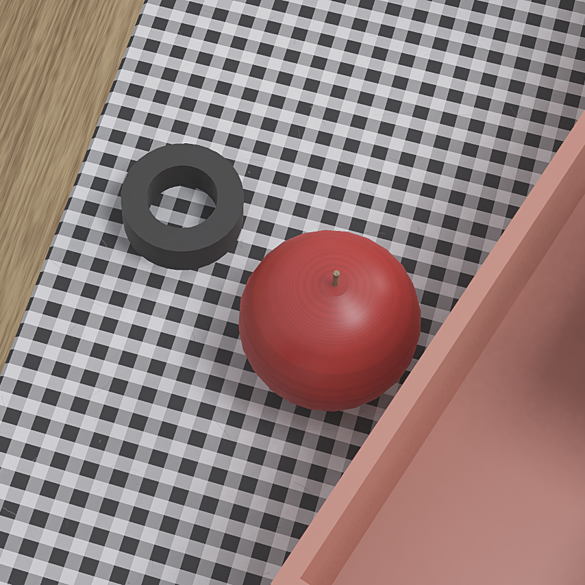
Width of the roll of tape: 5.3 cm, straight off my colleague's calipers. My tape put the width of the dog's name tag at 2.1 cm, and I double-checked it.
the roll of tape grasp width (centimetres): 5.3
